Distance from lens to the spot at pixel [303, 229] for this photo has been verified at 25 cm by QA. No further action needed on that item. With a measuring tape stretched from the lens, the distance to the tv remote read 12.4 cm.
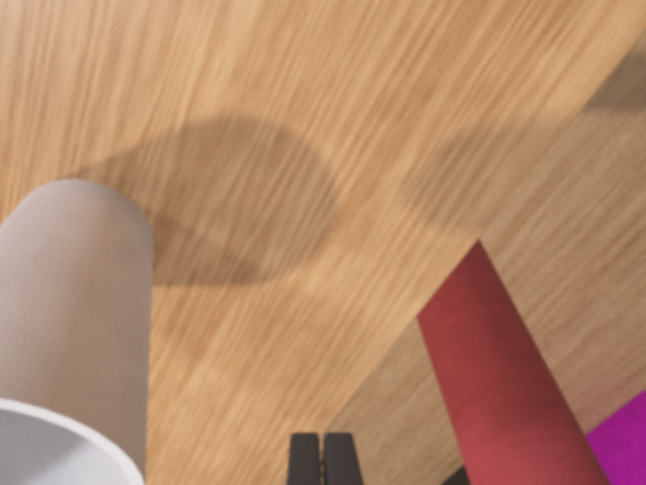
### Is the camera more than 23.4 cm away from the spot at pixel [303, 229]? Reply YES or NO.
YES.

